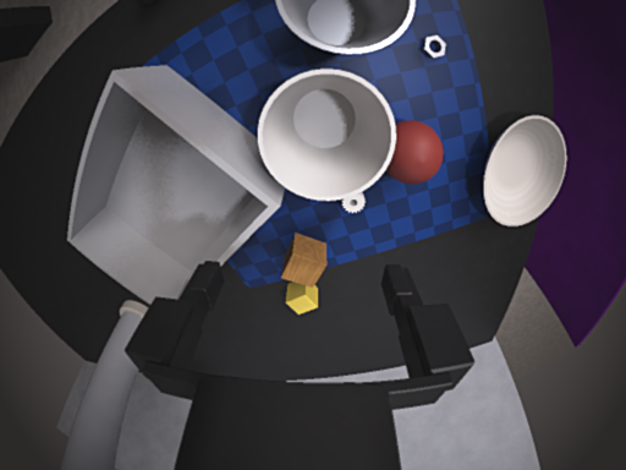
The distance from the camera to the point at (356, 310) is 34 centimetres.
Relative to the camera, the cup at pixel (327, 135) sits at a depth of 20.4 centimetres.
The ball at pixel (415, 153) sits 16.5 centimetres from the camera.
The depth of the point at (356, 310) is 34 centimetres.
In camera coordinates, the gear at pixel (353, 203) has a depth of 22.8 centimetres.
